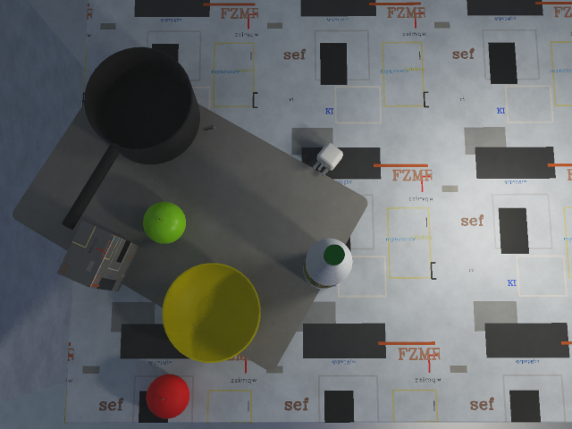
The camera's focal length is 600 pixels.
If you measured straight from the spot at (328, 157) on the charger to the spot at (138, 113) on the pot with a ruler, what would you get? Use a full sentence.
A straight line from the spot at (328, 157) on the charger to the spot at (138, 113) on the pot would be 397 mm long.
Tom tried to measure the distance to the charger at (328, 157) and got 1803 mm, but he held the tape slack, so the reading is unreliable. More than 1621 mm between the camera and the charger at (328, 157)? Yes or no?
No.
